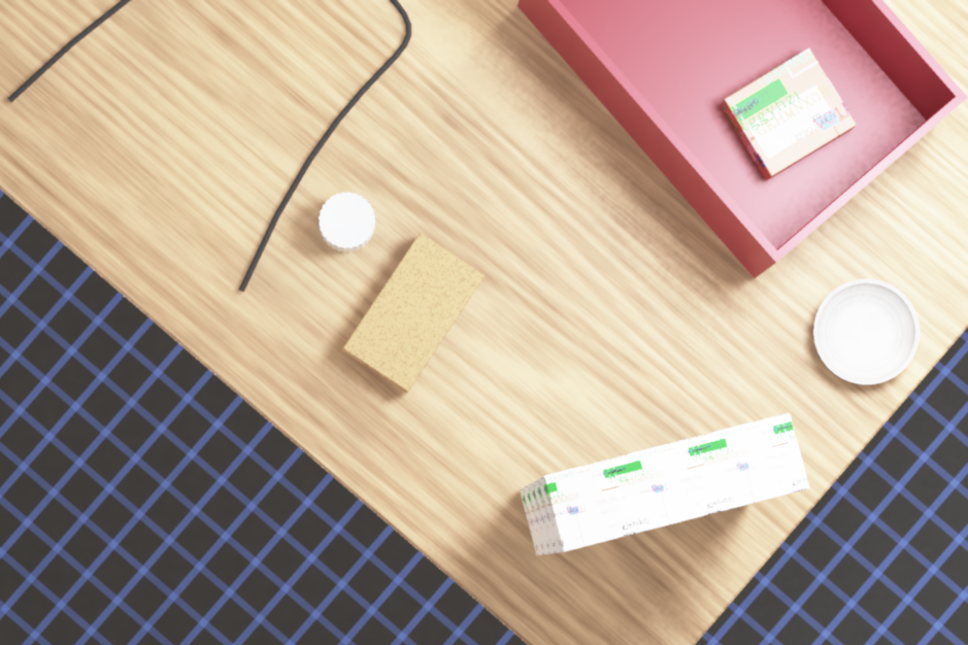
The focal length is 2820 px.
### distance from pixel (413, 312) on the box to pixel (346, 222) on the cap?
Around 0.09 m

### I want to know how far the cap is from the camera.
Around 2.3 m

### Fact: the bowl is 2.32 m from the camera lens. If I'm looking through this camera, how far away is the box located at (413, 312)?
Around 2.3 m

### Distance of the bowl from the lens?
2.32 m

